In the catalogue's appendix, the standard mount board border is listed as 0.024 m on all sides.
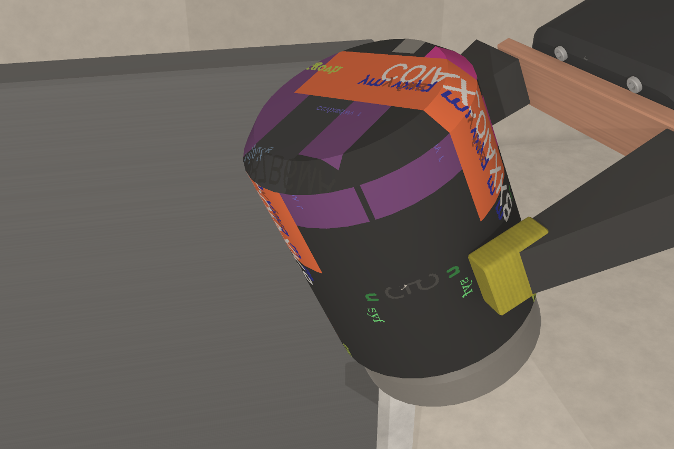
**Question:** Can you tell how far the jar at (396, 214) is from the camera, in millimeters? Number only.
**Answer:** 194

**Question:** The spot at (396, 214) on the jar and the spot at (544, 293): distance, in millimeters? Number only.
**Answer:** 2164

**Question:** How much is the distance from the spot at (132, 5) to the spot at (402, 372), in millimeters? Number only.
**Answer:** 2621

